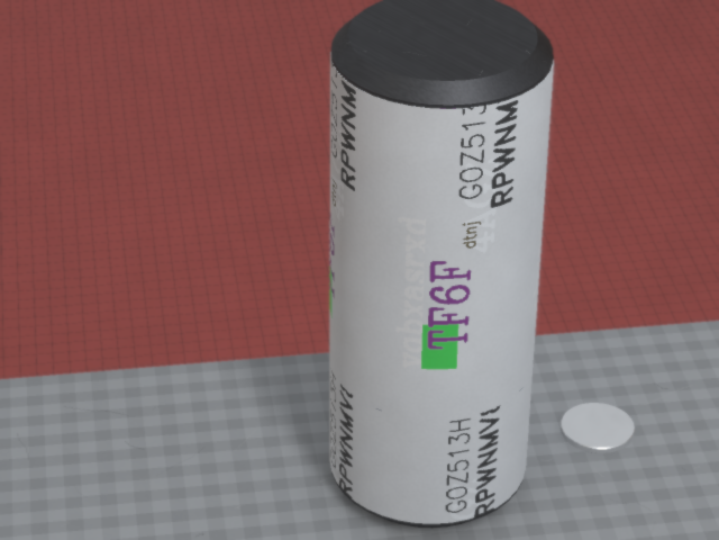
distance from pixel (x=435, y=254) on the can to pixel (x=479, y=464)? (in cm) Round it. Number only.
7
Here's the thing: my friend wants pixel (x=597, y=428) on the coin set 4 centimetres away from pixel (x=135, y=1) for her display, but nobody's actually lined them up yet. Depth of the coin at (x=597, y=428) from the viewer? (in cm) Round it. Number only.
59
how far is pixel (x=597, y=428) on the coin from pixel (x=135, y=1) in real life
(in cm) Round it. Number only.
169
